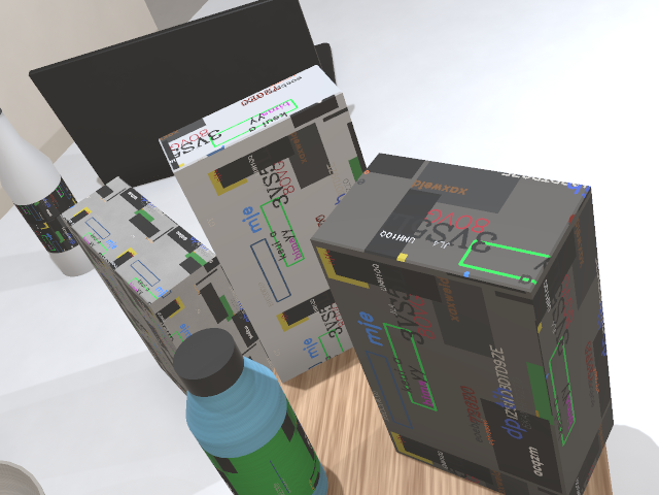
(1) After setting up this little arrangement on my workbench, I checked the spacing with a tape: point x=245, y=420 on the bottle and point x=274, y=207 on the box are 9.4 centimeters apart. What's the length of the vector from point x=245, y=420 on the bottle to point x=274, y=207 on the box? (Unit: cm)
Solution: You said it's 9.4 centimeters.
